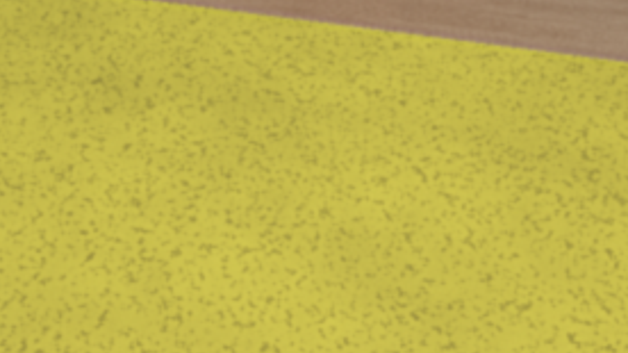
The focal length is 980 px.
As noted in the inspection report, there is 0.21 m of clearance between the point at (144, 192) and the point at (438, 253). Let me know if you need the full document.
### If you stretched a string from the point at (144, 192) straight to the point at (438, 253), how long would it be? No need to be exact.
0.21 m.

